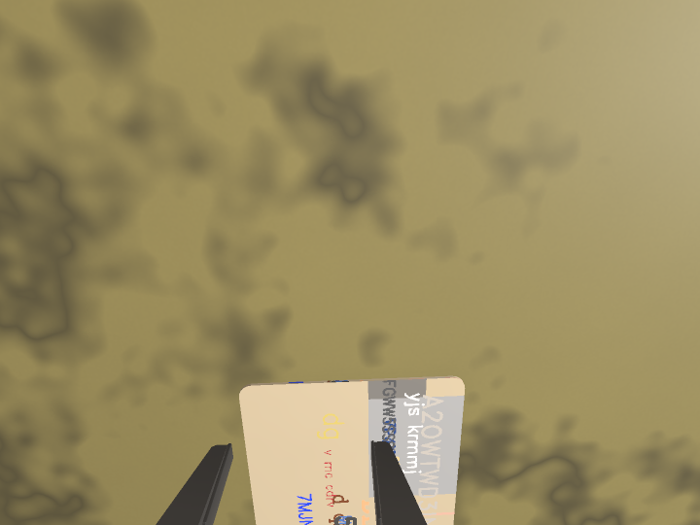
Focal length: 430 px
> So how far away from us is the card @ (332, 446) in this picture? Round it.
Around 0.11 meters
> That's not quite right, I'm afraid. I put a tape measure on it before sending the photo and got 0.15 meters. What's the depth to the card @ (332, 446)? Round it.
0.15 meters
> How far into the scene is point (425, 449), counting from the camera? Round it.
Around 0.15 meters
